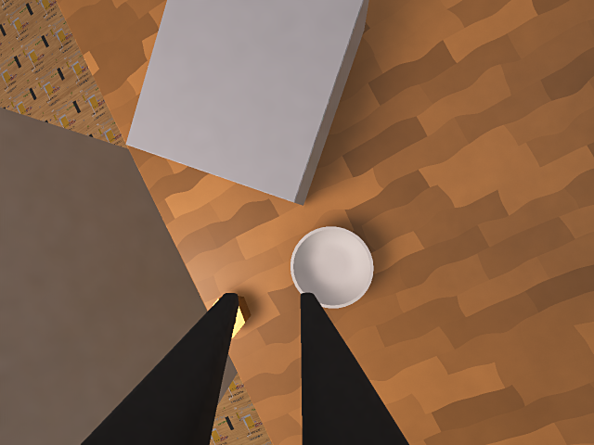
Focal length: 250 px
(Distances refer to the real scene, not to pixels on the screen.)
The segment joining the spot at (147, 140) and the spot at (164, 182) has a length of 3.1 inches.
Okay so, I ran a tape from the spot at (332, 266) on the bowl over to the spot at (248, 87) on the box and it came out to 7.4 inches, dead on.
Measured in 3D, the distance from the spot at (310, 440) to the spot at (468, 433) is 11.8 inches.
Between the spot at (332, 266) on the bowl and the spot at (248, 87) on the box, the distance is 7.4 inches.
